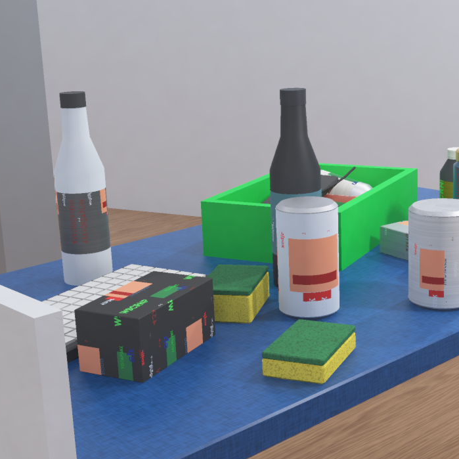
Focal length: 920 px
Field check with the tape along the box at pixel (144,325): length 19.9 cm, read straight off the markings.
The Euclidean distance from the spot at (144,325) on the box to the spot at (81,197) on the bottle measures 42.5 cm.
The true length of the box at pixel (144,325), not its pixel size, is 19.9 cm.
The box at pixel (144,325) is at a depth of 110.7 cm.
